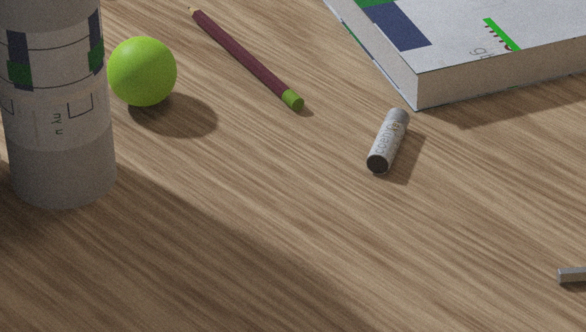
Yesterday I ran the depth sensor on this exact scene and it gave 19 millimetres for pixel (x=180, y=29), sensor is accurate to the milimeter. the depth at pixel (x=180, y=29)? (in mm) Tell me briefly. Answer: 19 millimetres can't be right. It looks like about 974 millimetres.
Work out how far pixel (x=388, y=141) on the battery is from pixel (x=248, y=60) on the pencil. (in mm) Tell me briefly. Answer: Around 129 millimetres, point to point.
